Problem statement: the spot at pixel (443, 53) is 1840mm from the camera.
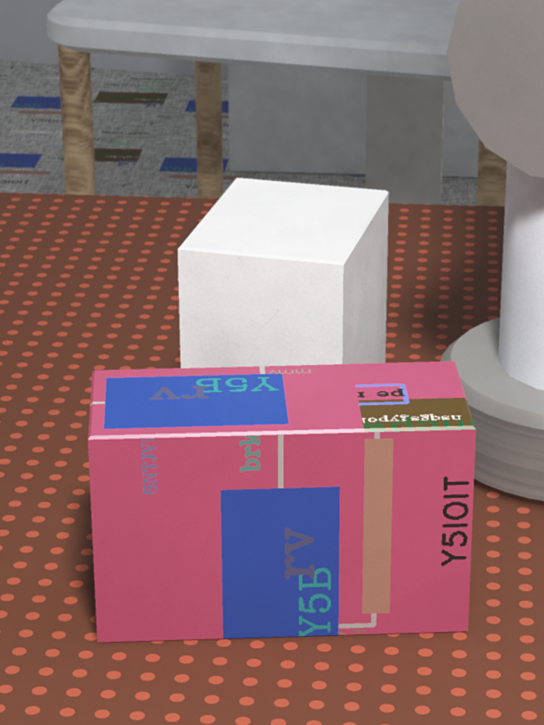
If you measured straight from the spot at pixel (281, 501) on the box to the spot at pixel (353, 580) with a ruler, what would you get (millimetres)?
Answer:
37mm
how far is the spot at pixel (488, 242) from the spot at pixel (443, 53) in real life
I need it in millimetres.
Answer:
866mm
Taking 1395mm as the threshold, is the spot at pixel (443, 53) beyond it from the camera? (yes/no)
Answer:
Yes
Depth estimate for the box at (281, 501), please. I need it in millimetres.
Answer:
663mm
